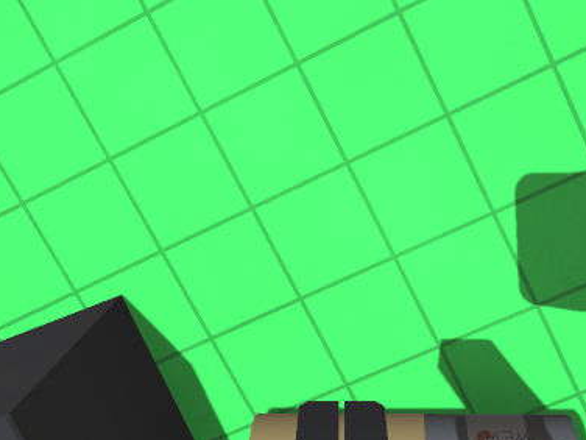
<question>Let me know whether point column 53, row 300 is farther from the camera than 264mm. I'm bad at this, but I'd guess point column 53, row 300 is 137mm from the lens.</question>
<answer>nope</answer>
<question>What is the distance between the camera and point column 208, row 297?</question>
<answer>~180mm</answer>
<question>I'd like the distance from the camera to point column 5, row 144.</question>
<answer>~176mm</answer>
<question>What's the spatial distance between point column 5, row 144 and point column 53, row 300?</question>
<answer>~38mm</answer>
